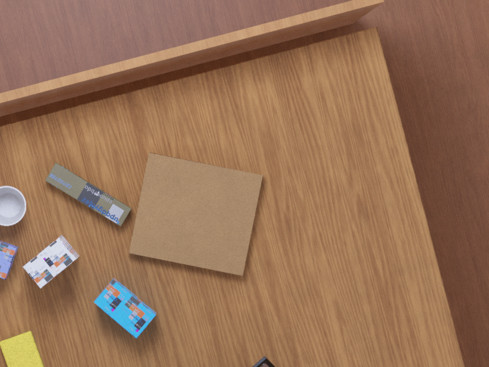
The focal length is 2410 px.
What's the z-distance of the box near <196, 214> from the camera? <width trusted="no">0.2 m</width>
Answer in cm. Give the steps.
Actual span ≈ 25.4 cm
Edge pixels: (139, 202), (253, 225)
Apparent span = √((253 − 139)² + (225 − 202)²) = 116 px
Distance from the camera = focal length × actual span ÷ apparent span = 2410 × 25.4 ÷ 116 = 527.7 cm
